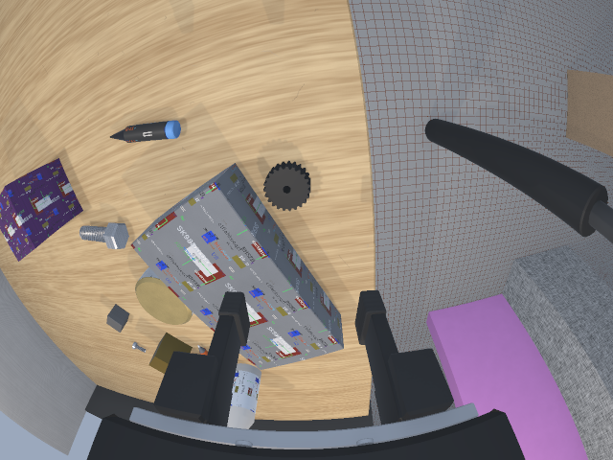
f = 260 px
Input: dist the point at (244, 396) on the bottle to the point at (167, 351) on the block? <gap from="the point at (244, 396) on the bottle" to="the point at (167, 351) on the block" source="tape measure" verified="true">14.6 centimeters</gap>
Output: 14.6 centimeters
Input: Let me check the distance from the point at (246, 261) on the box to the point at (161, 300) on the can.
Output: roughly 15.7 centimeters
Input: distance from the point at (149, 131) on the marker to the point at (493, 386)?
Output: roughly 136.1 centimeters
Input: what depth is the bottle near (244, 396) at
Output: roughly 34.3 centimeters
